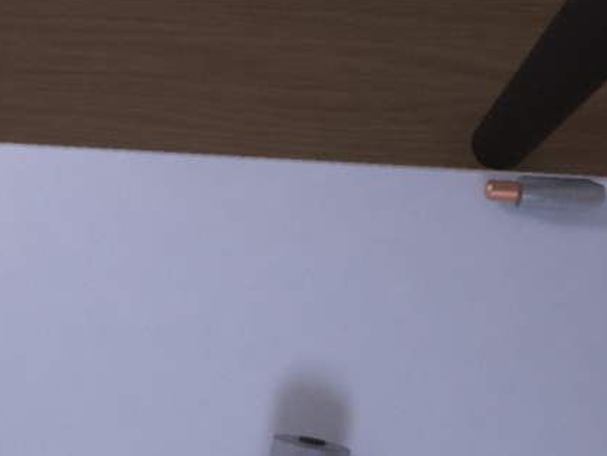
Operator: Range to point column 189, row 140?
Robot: Around 1163 mm.
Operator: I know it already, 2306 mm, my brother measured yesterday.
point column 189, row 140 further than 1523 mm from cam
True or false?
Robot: True.
